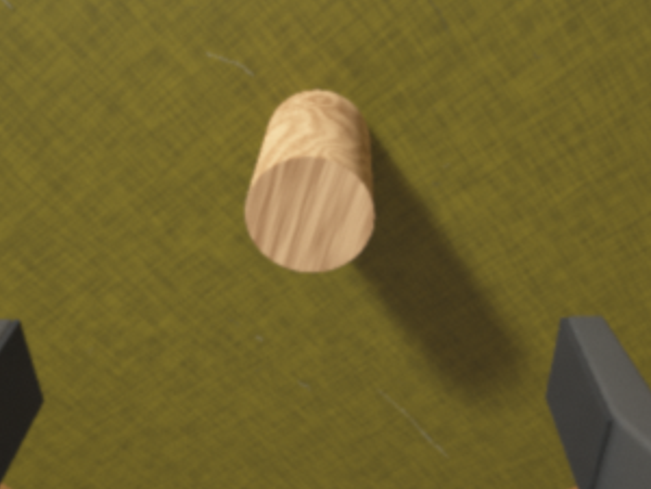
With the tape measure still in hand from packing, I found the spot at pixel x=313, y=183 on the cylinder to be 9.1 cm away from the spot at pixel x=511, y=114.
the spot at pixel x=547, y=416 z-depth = 31.8 cm
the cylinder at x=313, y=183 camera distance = 19.9 cm
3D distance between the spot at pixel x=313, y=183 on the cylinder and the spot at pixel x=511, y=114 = 9.1 cm
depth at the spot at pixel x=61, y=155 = 26.4 cm
